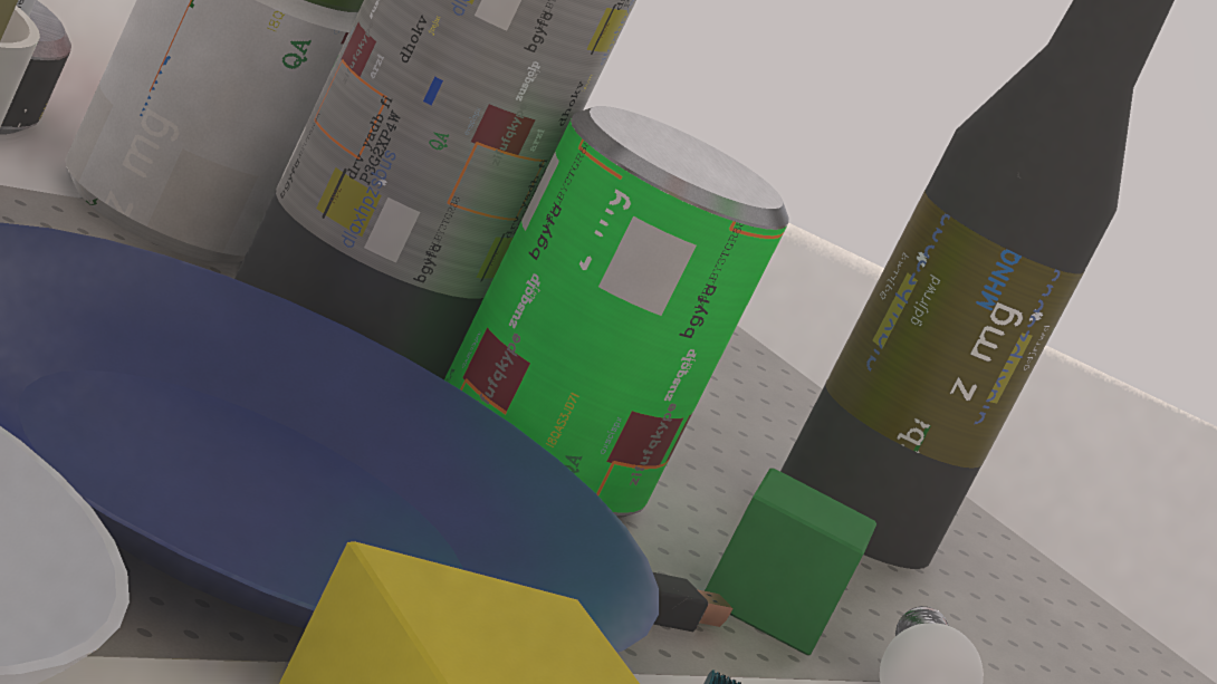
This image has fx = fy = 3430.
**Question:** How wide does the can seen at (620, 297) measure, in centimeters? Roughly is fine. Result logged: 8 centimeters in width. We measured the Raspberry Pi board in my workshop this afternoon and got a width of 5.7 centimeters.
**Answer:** 8

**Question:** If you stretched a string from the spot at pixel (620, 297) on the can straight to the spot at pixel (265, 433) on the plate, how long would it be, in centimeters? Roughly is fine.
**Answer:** 13

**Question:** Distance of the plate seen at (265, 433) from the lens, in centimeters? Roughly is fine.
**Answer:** 108

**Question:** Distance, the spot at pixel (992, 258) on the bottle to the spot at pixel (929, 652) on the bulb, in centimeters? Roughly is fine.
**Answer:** 19

